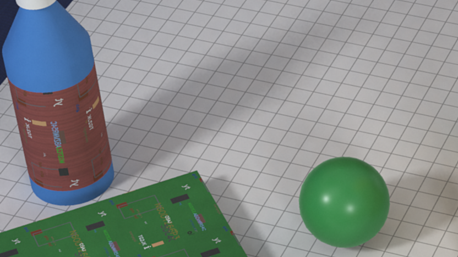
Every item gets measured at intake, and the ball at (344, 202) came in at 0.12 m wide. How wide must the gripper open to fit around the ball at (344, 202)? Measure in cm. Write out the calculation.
Actual span: about 12.0 cm (from the question)
There's nothing to calculate: the width is 12.0 cm.
